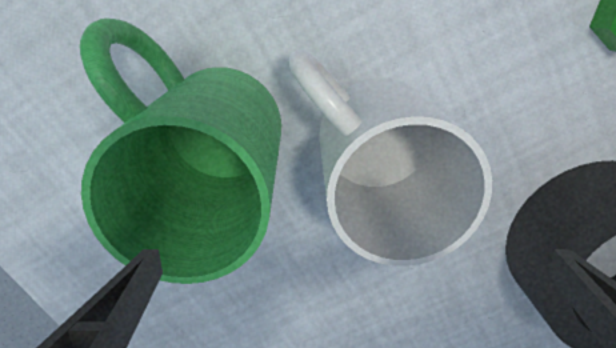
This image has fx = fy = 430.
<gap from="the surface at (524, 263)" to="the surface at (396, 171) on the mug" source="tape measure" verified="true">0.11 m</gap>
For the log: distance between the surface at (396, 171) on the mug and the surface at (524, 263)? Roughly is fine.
0.11 m.
